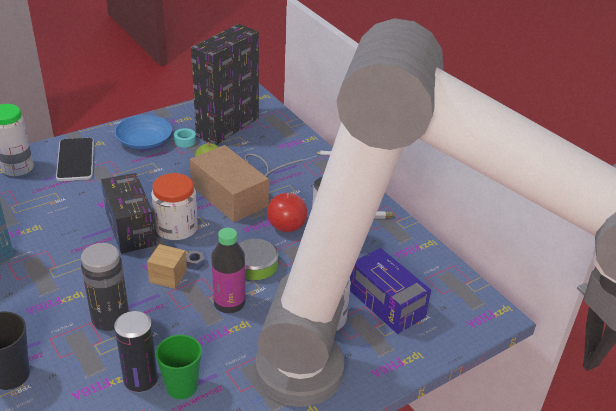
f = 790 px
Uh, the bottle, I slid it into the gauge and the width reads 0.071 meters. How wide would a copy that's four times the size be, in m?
0.284 meters

